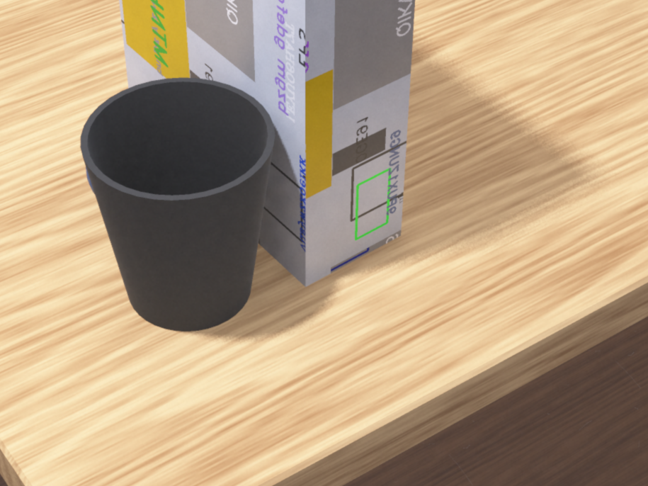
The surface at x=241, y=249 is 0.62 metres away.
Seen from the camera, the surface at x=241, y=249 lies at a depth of 0.62 metres.
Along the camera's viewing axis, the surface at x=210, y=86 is 0.633 metres out.
